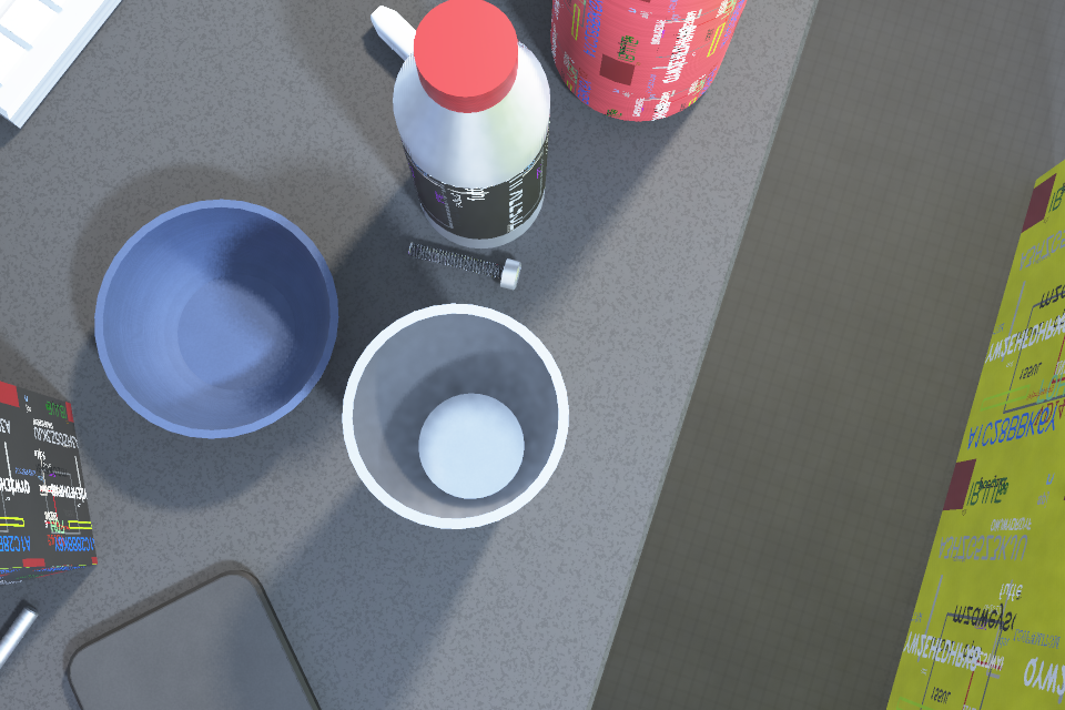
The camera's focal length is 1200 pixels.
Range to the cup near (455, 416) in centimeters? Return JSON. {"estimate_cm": 46}
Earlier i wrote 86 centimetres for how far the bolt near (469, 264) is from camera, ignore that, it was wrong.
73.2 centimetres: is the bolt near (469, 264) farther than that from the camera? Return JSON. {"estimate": false}
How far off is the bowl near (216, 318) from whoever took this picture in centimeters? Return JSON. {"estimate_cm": 46.6}
